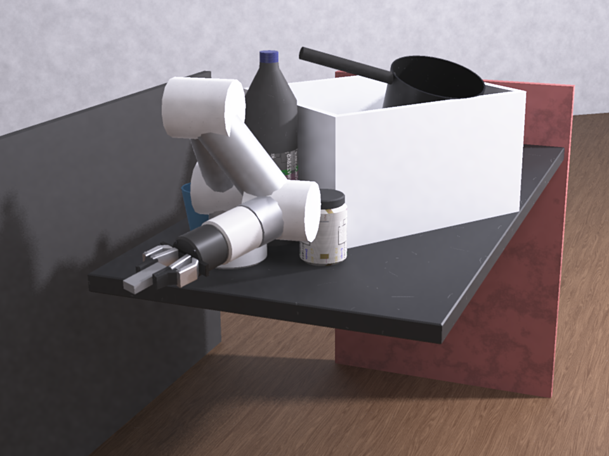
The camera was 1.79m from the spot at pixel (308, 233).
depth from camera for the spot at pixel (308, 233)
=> 1.79m
